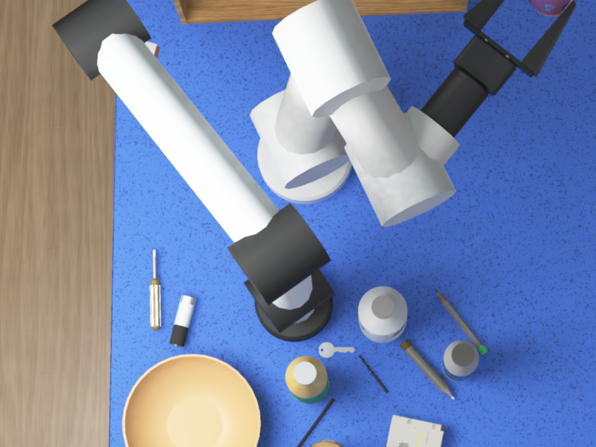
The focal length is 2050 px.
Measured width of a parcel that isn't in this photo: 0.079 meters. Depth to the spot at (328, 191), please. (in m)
2.8 meters
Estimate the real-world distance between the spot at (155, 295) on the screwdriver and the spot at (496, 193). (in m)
0.5 meters
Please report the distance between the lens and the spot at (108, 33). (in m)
2.4 meters
